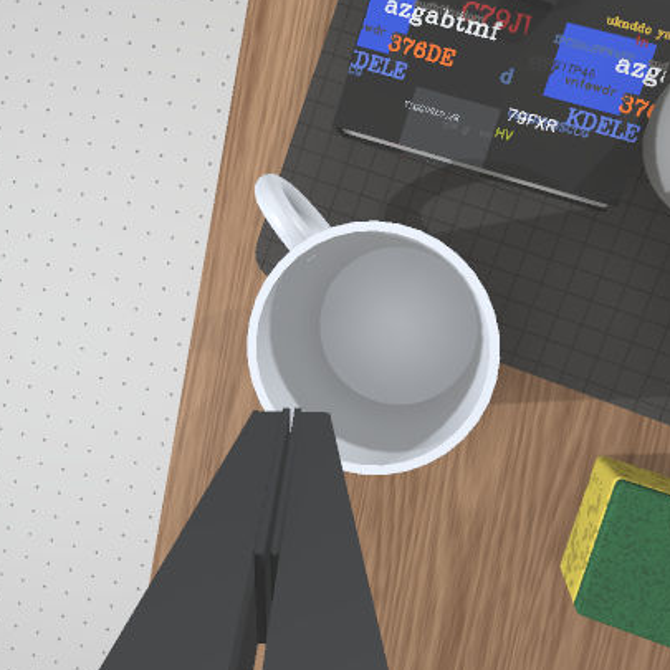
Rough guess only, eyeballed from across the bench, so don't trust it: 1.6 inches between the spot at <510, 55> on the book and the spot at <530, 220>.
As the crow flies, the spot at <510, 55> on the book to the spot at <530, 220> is 2.8 inches.
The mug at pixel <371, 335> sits 11.6 inches from the camera.
